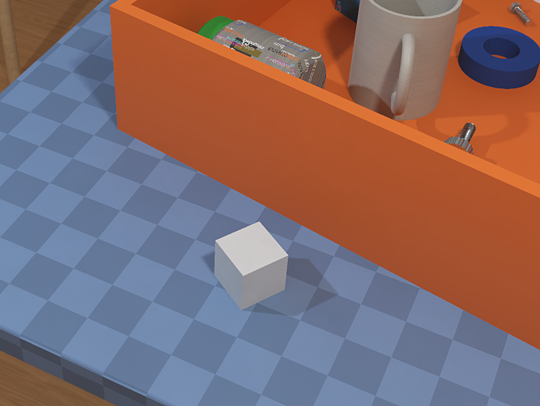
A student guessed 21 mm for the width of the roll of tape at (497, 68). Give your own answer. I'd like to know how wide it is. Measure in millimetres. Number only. 67
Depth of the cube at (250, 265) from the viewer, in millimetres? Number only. 591
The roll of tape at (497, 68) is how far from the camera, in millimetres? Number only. 784
